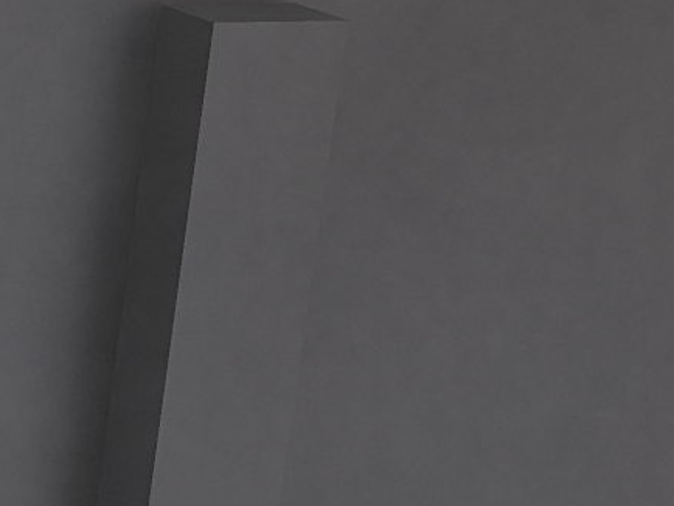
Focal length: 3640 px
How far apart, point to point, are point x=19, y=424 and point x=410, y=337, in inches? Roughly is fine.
Approximately 6 in

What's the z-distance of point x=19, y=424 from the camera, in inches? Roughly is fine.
Approximately 44 in

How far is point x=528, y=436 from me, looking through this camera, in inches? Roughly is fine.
Approximately 50 in

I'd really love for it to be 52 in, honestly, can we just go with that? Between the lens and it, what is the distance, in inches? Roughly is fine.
Approximately 50 in

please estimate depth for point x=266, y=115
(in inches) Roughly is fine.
Approximately 44 in

